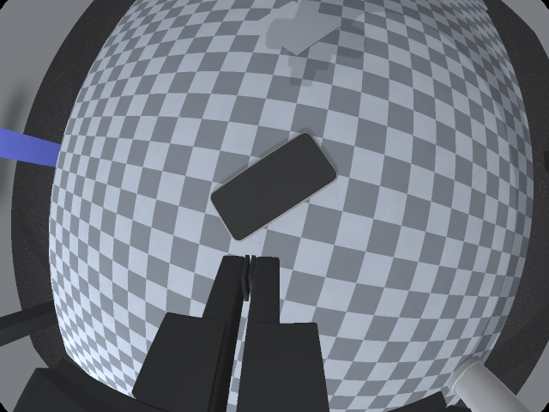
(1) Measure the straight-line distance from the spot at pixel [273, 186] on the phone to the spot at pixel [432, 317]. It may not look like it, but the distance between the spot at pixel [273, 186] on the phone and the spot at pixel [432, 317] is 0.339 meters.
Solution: 0.339 meters
